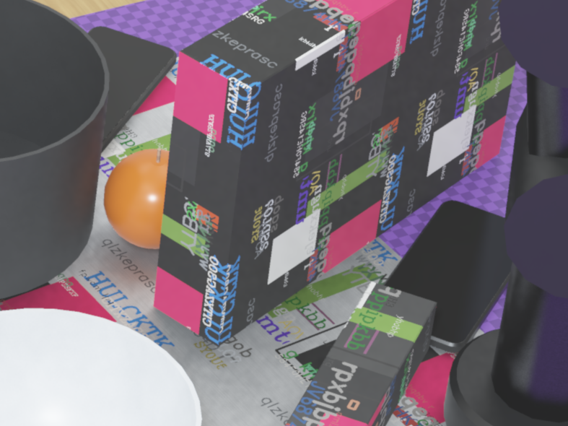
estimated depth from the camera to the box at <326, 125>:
2 m
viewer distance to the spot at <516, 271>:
1.9 m
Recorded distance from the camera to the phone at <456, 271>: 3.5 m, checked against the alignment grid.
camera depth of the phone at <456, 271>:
3.5 m
